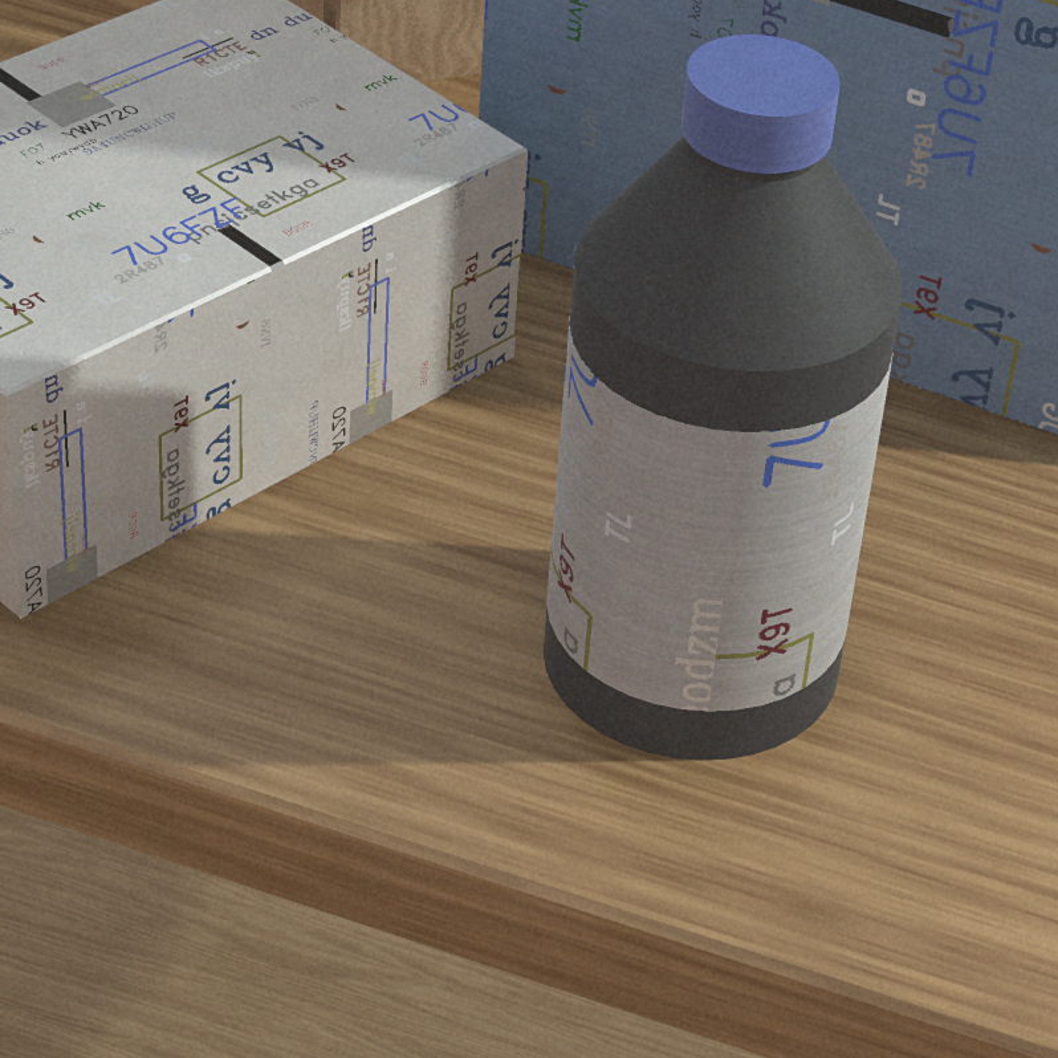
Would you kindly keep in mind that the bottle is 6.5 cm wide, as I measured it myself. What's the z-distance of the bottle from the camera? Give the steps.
Actual span ≈ 6.5 cm (given)
Opposite edges: (565, 383), (882, 411)
Span in the image = √((882 − 565)² + (411 − 383)²) = 318 px
Focal length ≈ 2990 px
Depth = focal length × actual span ÷ span in the image = 2990 × 6.5 ÷ 318 = 61.1 cm
